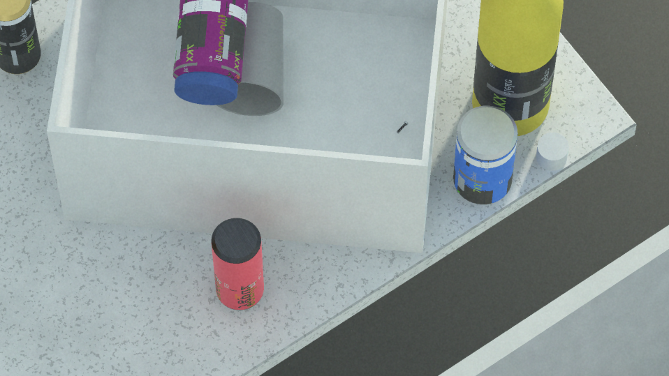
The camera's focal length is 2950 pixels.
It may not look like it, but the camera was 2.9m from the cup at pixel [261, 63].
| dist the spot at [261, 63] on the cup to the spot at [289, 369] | 0.71m. |
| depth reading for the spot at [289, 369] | 3.53m. |
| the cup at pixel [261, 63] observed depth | 2.9m. |
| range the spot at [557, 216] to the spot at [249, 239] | 0.92m. |
